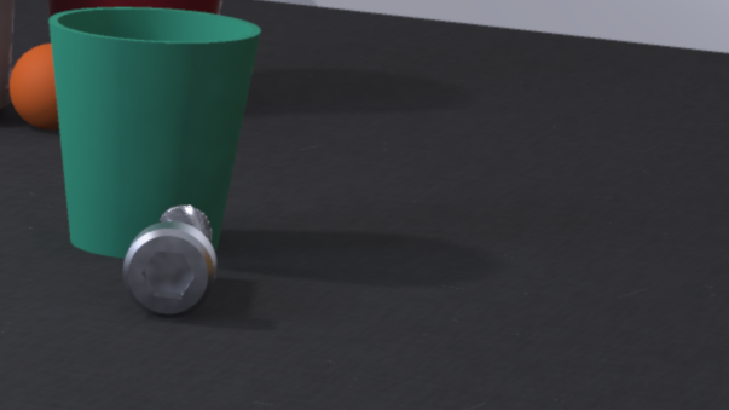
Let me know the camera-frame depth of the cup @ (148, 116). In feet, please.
4.8

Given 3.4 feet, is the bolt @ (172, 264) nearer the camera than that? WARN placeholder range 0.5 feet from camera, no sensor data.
nope

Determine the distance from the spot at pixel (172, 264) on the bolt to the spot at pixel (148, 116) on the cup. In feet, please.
0.3

